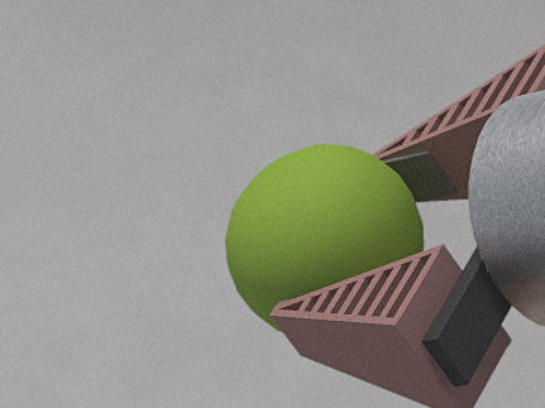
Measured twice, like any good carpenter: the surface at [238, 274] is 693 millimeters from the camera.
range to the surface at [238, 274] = 693 millimeters
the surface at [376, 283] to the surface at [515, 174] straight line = 43 millimeters
